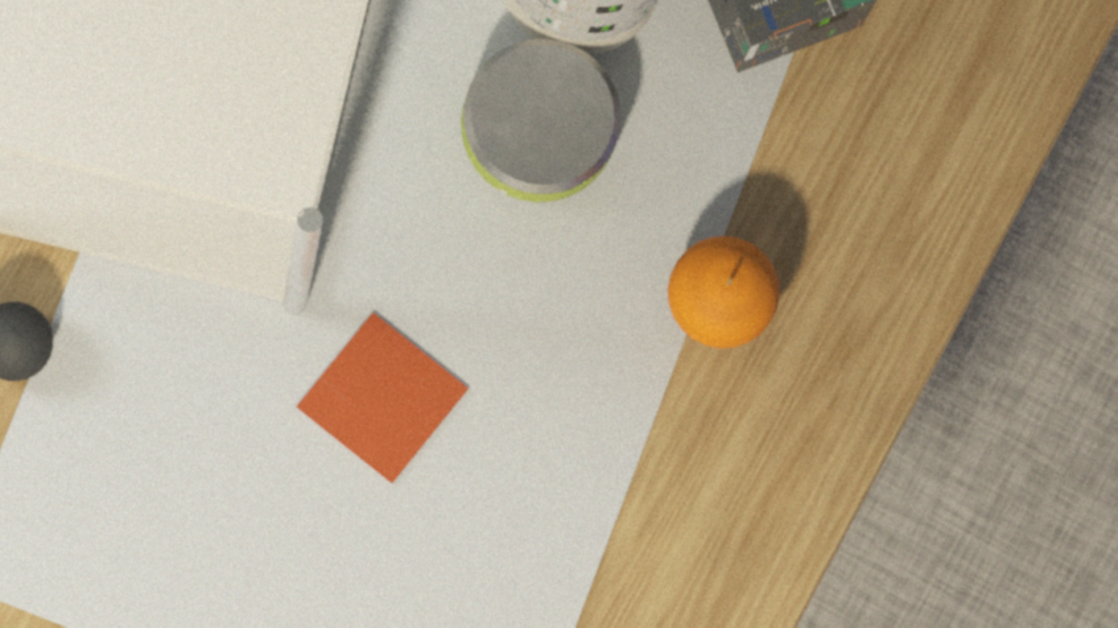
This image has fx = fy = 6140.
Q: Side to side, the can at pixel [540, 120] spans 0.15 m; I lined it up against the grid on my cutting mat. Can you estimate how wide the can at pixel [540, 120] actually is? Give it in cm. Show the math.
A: Physical size = 15.0 cm (given)
There's nothing to calculate: the width is 15.0 cm.
